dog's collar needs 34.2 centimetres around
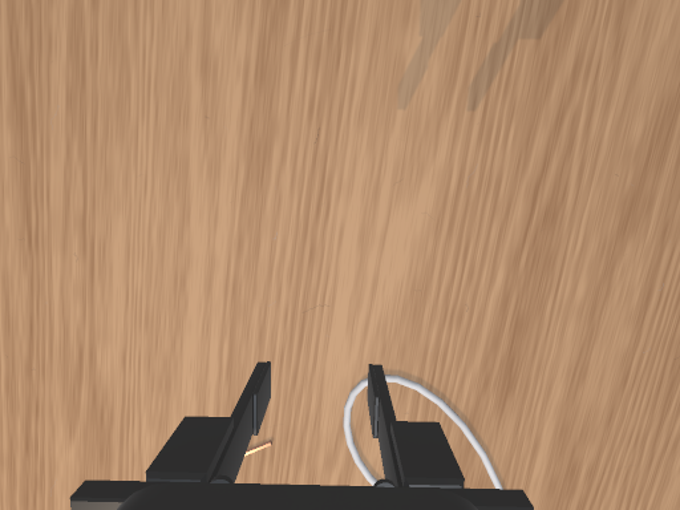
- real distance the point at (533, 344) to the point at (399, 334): 10.8 centimetres
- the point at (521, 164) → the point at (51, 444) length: 43.6 centimetres
